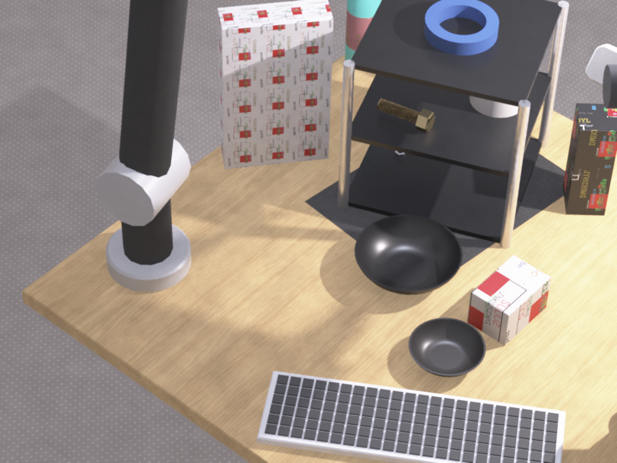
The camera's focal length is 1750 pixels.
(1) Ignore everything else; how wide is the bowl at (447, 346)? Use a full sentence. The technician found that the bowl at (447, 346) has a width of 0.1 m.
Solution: In reality, the bowl at (447, 346) is 0.1 m wide.
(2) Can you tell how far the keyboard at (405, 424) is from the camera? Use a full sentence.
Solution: Measured from the camera, the keyboard at (405, 424) is 2.18 m away.
